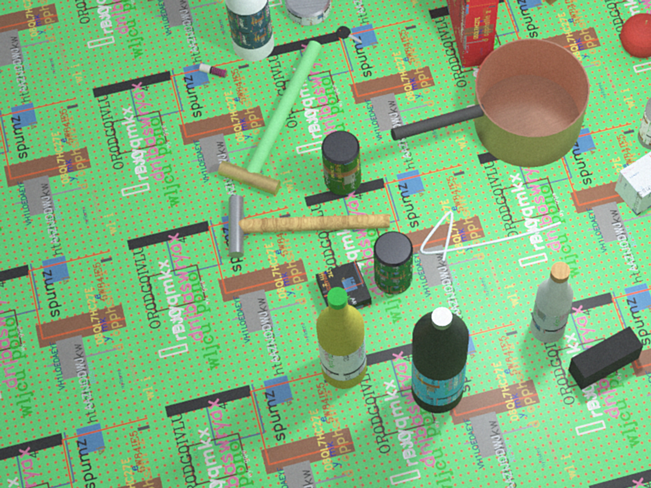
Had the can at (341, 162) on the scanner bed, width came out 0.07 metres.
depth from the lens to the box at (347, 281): 2.86 metres
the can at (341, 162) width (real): 0.07 metres
